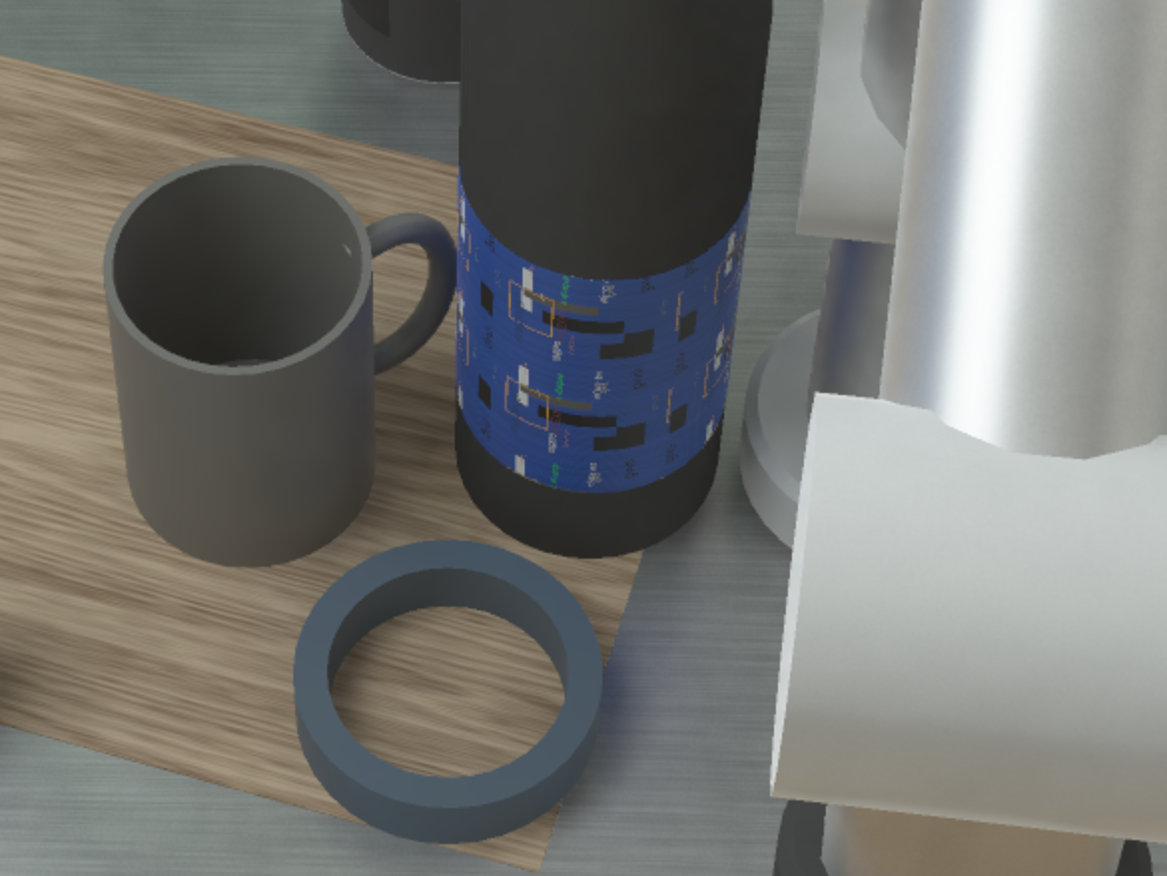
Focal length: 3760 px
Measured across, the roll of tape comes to 3.8 inches.
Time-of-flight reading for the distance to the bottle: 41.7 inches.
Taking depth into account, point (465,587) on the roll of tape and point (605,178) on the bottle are 7.7 inches apart.
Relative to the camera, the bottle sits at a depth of 41.7 inches.
